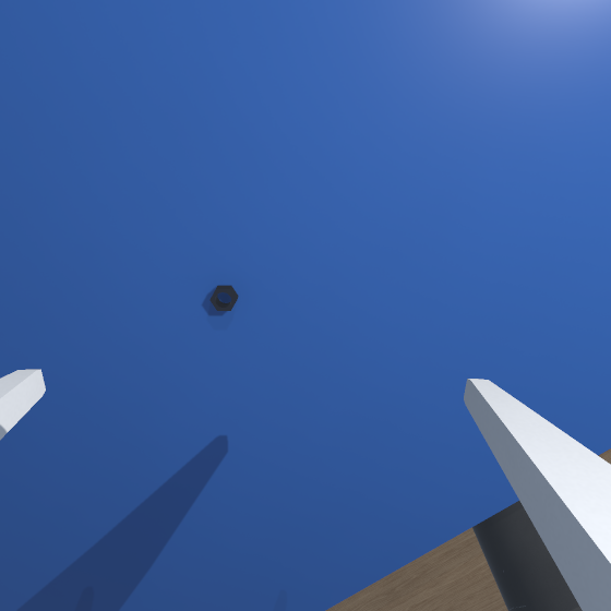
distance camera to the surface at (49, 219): 6.4 inches
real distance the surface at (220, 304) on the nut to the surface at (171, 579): 7 inches
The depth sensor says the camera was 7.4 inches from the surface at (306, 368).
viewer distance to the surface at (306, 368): 7.4 inches
